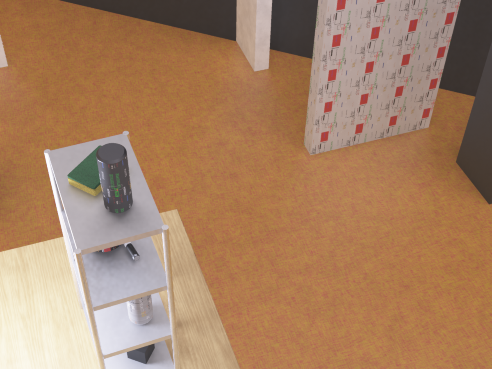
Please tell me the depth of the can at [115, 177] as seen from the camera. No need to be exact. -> about 134 centimetres
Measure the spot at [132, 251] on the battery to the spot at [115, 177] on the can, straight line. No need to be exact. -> about 26 centimetres
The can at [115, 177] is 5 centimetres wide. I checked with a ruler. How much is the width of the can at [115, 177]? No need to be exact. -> 5 centimetres
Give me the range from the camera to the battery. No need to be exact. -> about 148 centimetres
